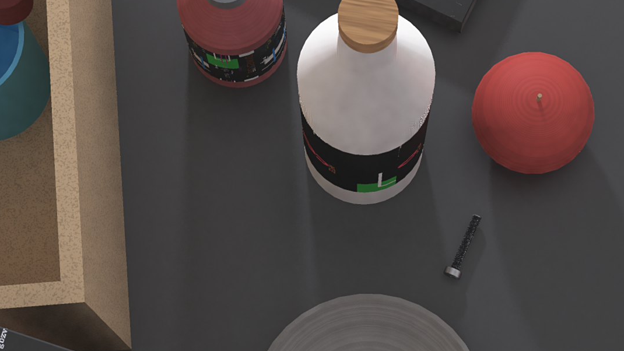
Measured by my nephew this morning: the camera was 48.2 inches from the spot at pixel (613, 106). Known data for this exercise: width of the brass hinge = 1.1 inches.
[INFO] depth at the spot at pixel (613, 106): 48.2 inches
